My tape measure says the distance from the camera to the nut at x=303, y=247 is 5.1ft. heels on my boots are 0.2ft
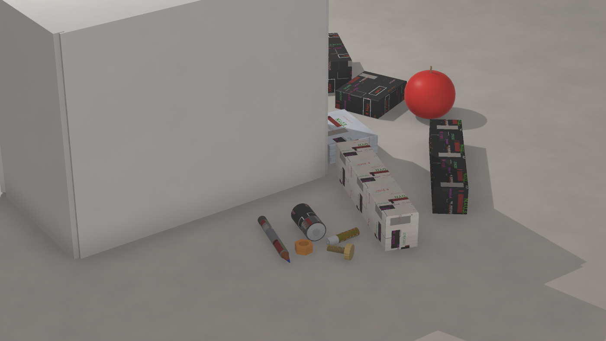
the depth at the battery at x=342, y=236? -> around 5.2ft
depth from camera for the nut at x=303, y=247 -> 5.1ft
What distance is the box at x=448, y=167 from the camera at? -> around 5.5ft
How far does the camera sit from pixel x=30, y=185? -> around 5.3ft
